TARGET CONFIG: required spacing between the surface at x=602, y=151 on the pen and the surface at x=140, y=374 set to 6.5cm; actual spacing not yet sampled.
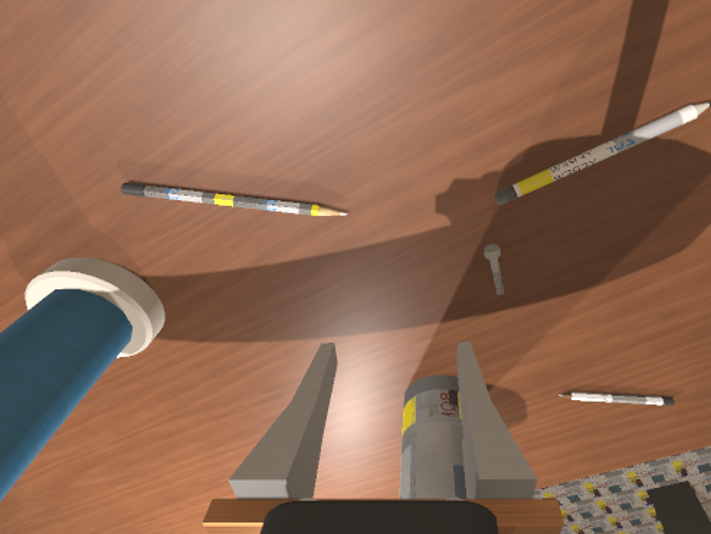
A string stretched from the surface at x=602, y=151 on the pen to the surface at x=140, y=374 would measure 43cm.
